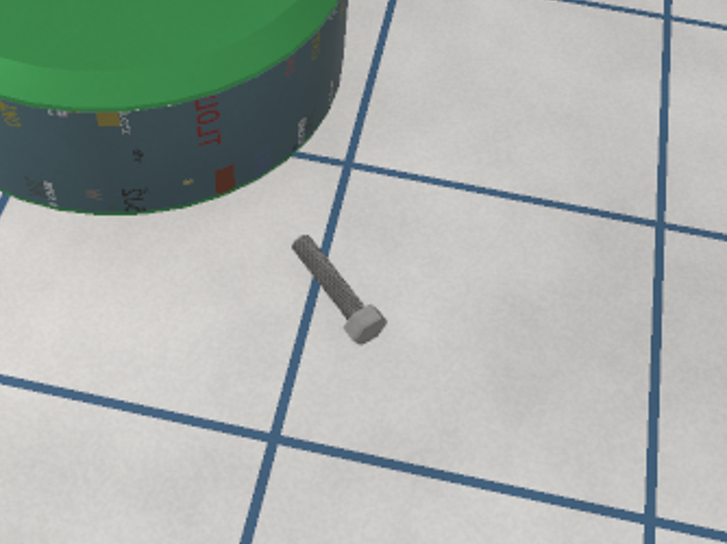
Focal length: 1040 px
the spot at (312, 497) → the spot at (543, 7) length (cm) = 12.6
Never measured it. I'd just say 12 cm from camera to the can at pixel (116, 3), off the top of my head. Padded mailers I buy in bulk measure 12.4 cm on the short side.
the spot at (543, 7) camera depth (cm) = 23.1
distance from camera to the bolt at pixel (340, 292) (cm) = 17.7
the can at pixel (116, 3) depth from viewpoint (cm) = 17
